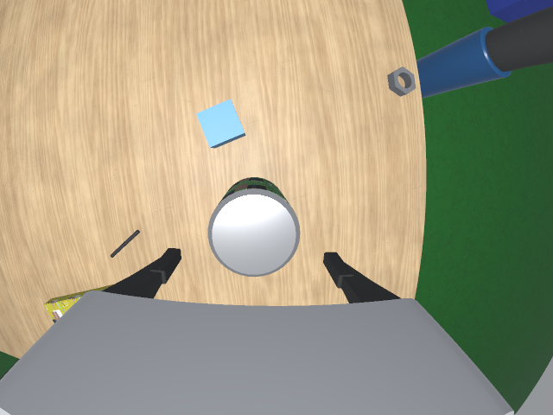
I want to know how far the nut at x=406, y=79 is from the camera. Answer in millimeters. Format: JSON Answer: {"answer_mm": 286}
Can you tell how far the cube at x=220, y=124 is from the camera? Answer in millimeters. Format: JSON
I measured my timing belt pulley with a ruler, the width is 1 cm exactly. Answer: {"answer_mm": 252}
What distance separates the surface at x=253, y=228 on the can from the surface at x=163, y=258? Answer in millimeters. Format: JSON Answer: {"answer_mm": 83}
